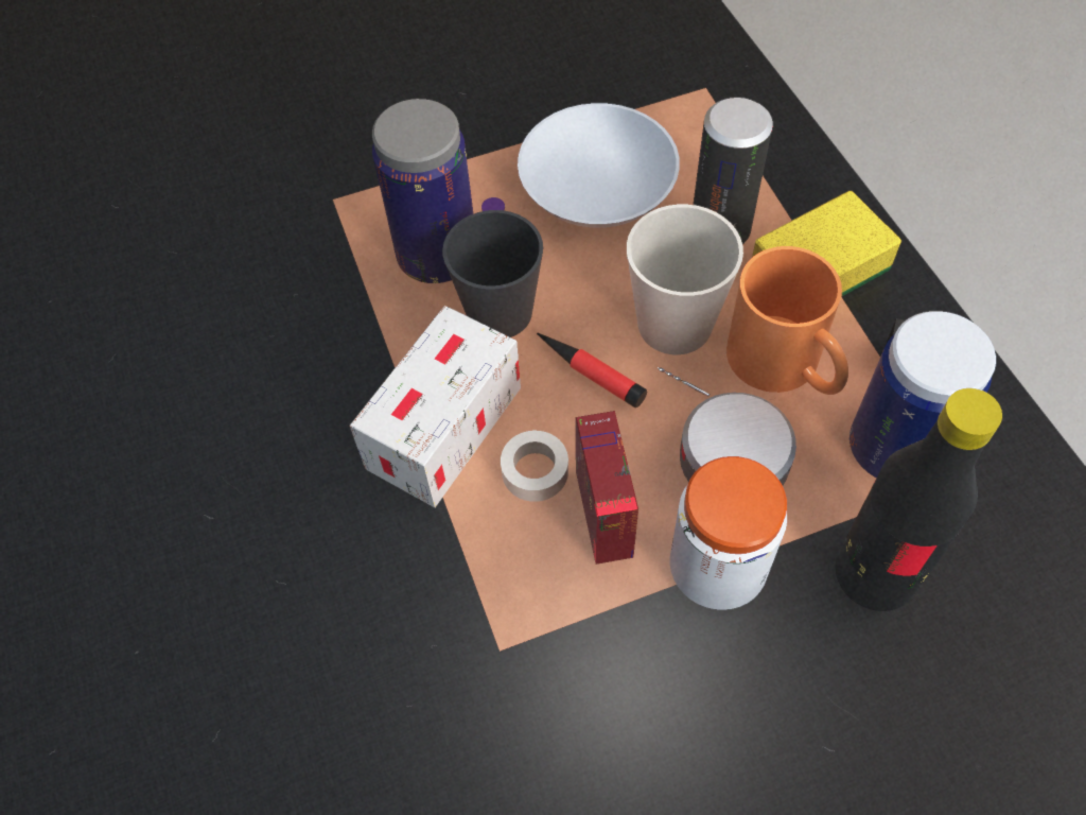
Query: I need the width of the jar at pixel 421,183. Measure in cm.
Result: around 6.8cm
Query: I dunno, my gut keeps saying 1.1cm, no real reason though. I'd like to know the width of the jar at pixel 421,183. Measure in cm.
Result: around 6.8cm
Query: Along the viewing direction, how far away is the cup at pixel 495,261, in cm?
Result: around 91.9cm
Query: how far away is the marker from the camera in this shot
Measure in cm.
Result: around 87.9cm
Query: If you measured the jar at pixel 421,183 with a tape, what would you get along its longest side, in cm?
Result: around 15.8cm
